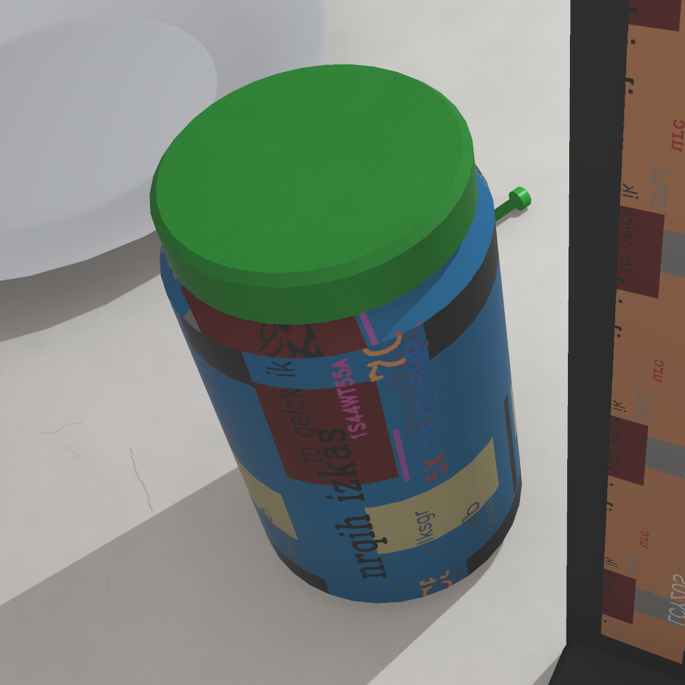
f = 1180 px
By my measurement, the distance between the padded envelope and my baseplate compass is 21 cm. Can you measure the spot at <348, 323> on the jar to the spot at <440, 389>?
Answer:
Straight line: 3.2 cm.
